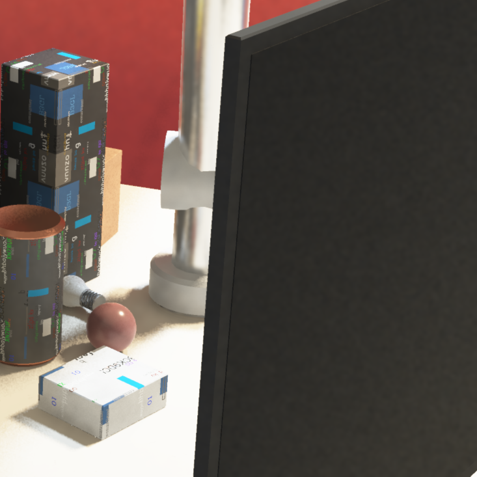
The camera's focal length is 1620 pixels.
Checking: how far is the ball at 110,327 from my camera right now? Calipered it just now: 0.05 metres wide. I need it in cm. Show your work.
True size ≈ 5.0 cm (from the question)
Endpoints: (87, 322), (135, 330)
Size in the image = √((135 − 87)² + (330 − 322)²) = 49 px
Depth = focal length × true size / size in the image = 1620 × 5.0 / 49 = 165.3 cm
